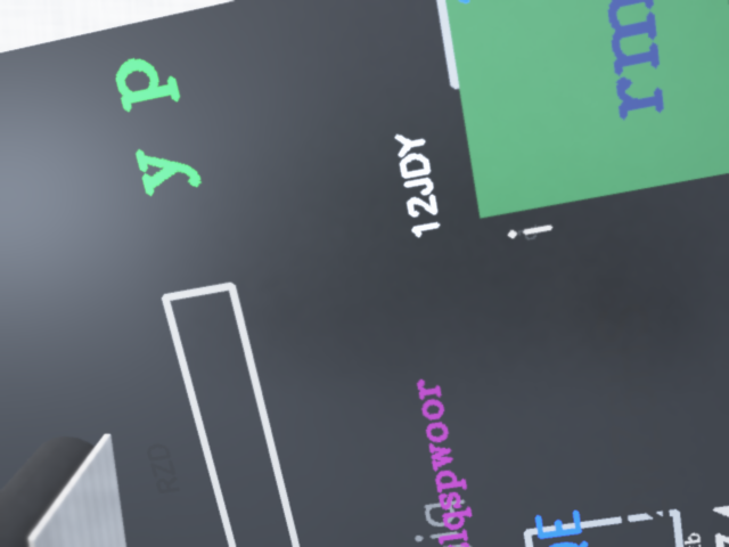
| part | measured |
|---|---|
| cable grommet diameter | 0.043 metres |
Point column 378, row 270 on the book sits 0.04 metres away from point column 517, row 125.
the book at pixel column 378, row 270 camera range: 0.15 metres
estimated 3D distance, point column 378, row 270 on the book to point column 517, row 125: 0.04 metres
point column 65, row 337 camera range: 0.16 metres
